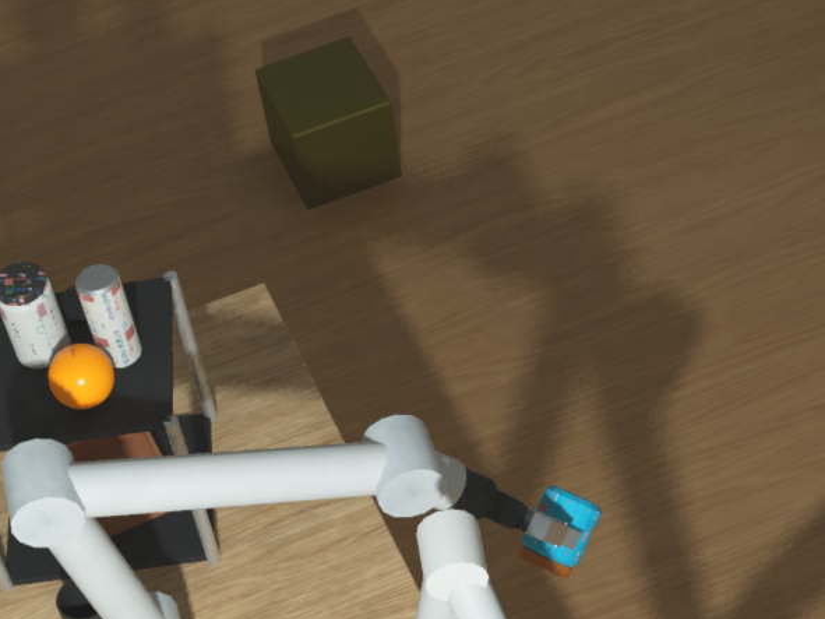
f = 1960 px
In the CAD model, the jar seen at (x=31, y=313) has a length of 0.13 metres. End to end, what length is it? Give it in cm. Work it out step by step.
True span ≈ 13.0 cm, as given
There's nothing to calculate: the length is 13.0 cm.
